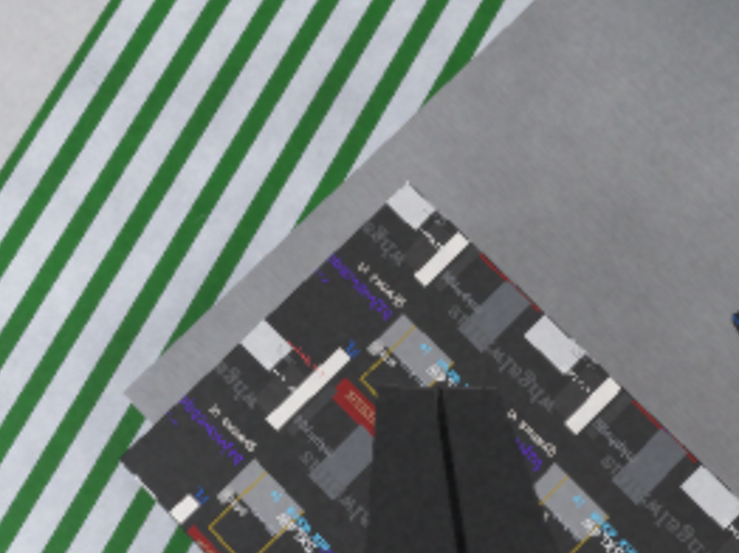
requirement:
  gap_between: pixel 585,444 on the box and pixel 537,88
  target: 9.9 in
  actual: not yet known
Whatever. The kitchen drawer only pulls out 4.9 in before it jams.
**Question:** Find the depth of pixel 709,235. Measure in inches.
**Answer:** About 18.4 in.

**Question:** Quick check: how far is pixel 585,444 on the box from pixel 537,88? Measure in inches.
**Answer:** About 7.5 in.

